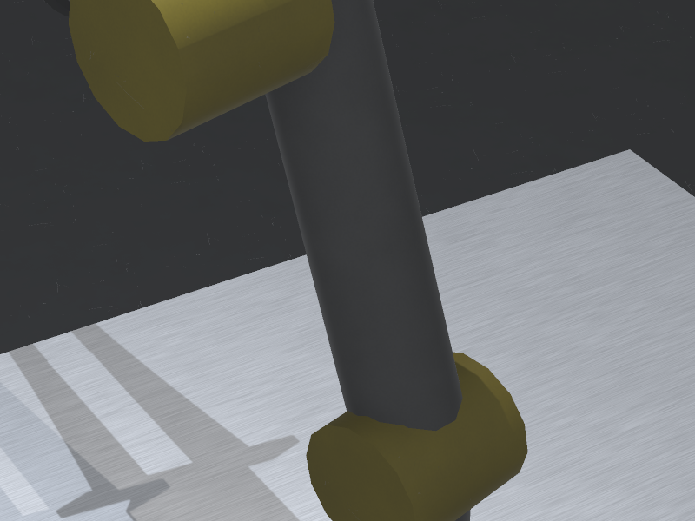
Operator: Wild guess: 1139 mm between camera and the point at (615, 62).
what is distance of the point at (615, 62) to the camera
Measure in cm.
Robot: 261.6
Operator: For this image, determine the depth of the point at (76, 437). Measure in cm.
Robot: 91.4
